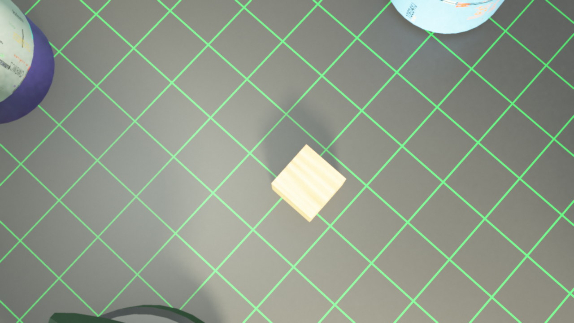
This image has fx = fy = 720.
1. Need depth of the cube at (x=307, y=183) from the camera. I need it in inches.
Roughly 17 in
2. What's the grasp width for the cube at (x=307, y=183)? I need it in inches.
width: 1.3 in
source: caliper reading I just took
1.3 in
